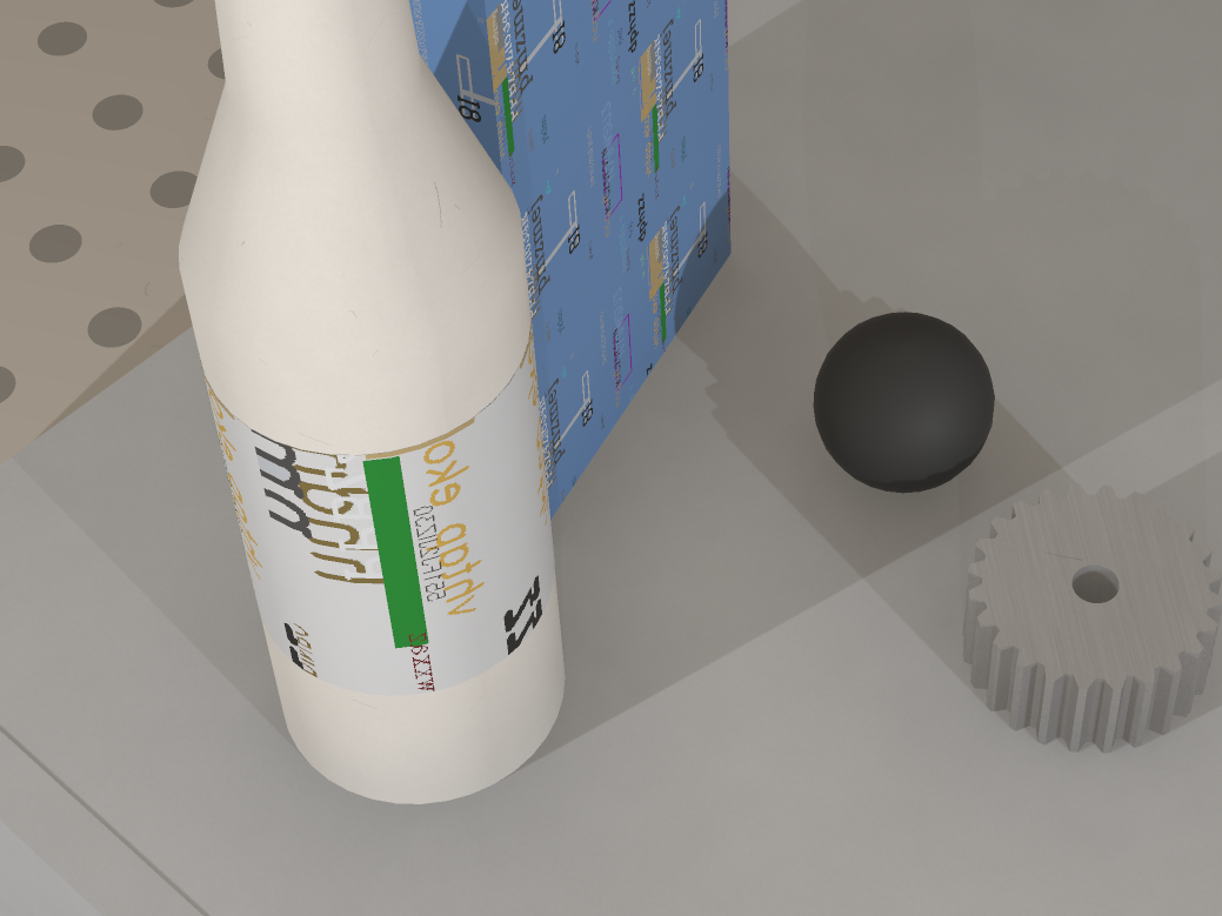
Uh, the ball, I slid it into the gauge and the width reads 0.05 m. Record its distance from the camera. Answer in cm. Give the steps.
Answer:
Real size: about 5.0 cm (your figure)
Endpoints: (814, 402), (994, 402)
Size in pixels = 994 - 814 = 180 px
Focal length: about 2890 px
Distance = focal length * real size / size in pixels = 2890 * 5.0 / 180 = 80.3 cm
